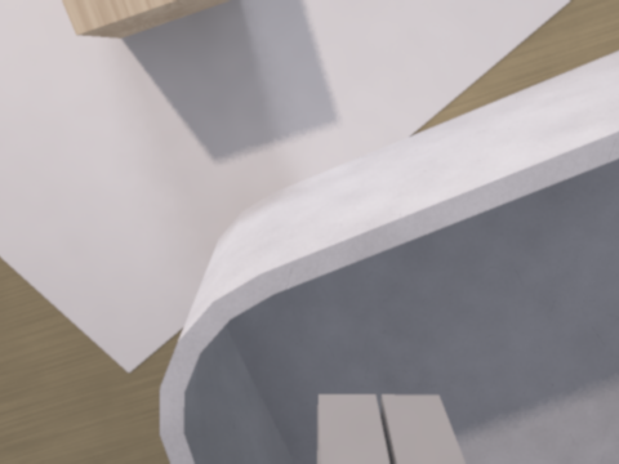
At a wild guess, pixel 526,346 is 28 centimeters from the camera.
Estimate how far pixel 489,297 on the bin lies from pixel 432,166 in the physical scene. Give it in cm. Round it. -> 9
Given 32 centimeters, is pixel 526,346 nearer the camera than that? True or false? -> true
